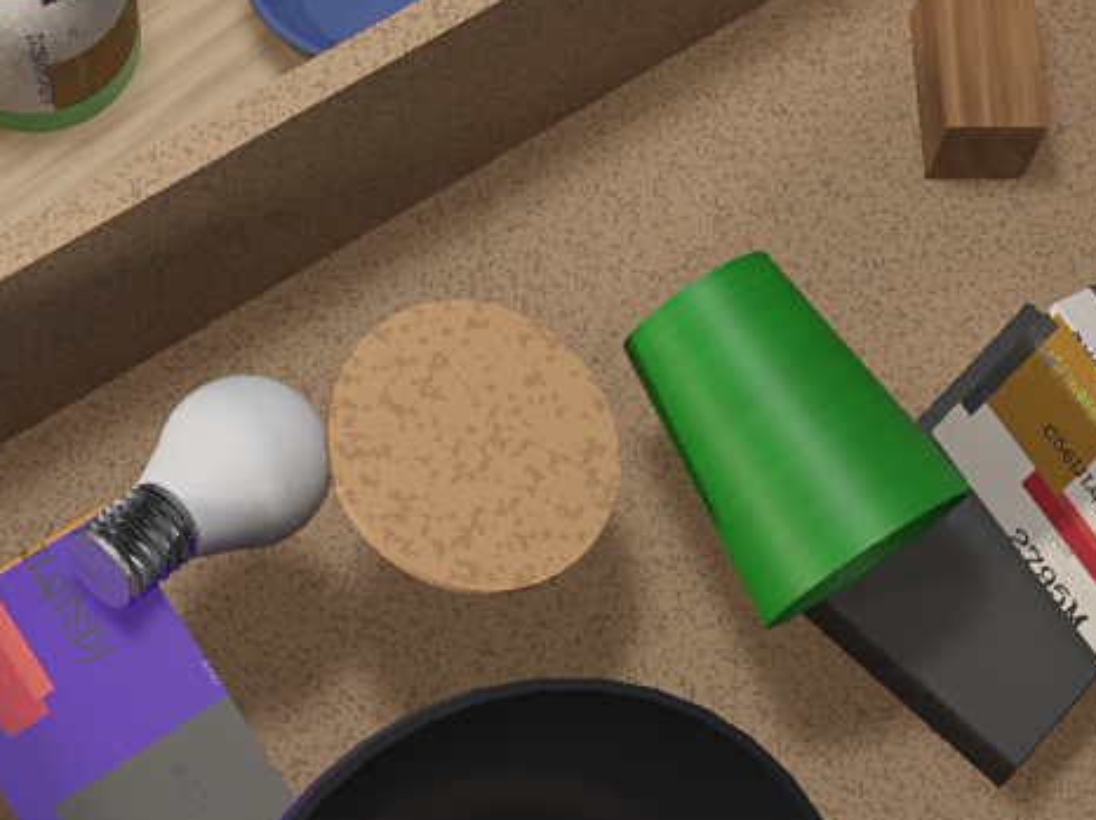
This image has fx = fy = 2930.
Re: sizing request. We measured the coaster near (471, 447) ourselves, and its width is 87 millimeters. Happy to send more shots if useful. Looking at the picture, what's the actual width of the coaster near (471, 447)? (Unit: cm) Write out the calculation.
Physical span ≈ 8.7 cm, as given
No estimate is needed, so the answer is 8.7 cm.
